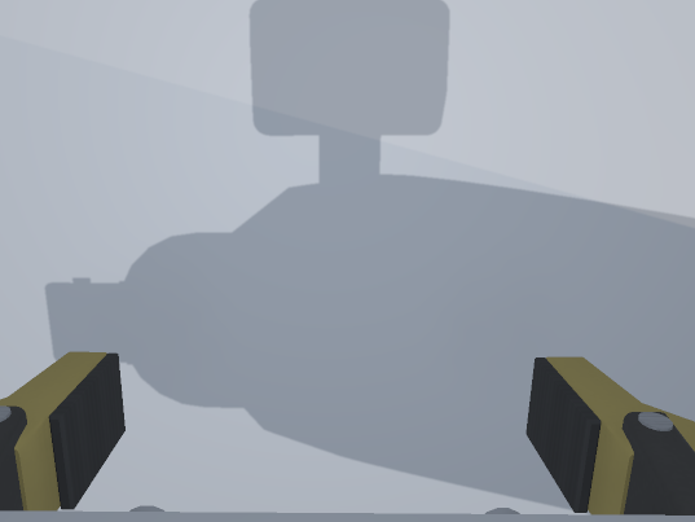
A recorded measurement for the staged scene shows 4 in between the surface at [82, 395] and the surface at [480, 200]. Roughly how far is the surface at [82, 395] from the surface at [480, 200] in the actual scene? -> 4 in
